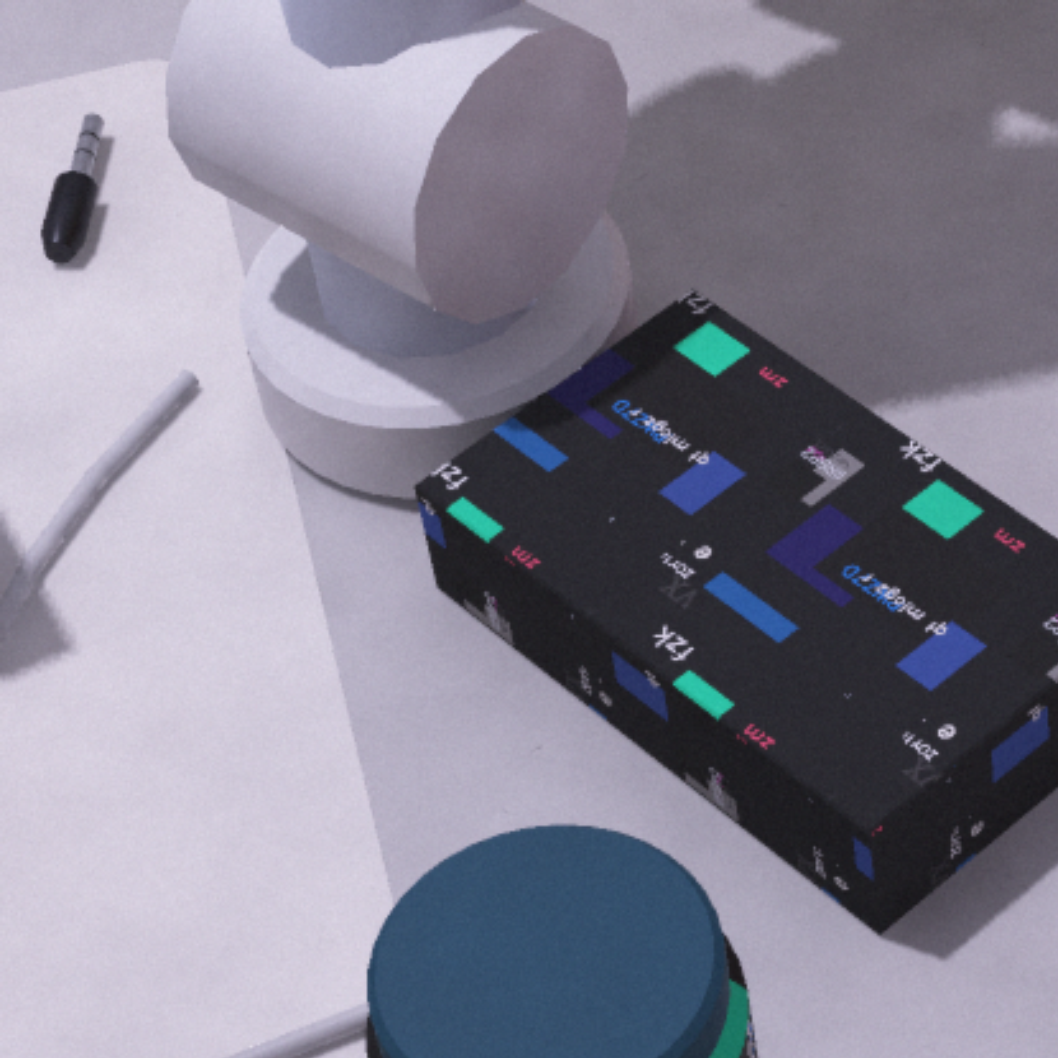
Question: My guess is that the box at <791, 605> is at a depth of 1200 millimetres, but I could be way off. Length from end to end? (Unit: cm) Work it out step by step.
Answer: Distance ≈ 95.3 cm
Opposite edges: (541, 397), (1046, 793)
Apparent size = √((1046 − 541)² + (793 − 397)²) = 642 px
Focal length ≈ 3760 px
Physical size = distance × apparent size / focal length = 95.3 × 642 / 3760 = 16.3 cm
